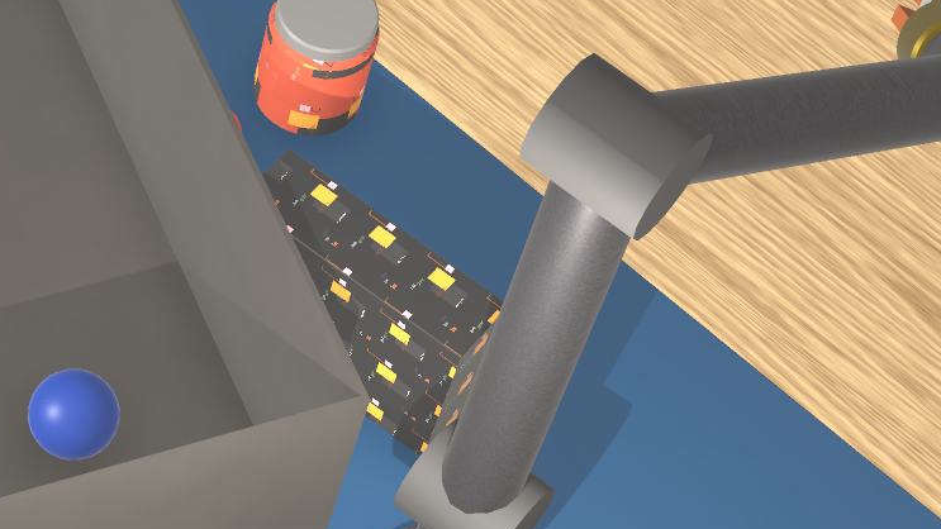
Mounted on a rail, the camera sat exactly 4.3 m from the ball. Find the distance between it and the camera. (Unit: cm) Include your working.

Depth = 430.0 cm, as given
So the depth is 430.0 cm.
